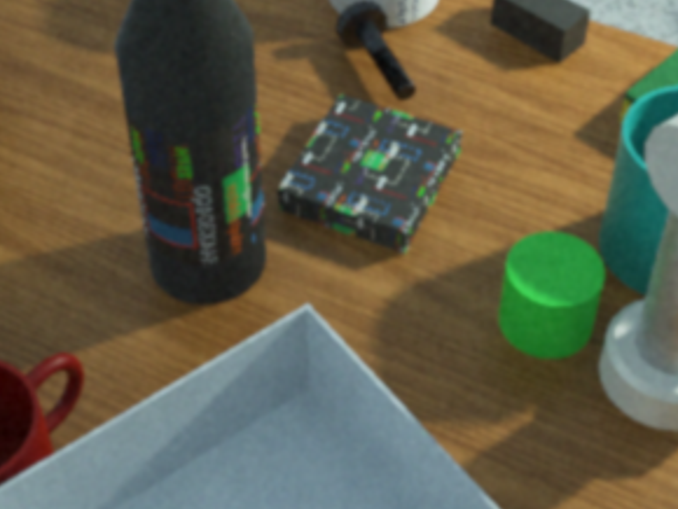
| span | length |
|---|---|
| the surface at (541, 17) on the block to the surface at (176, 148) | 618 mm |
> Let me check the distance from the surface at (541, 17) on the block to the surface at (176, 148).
The stated value is 618 mm.
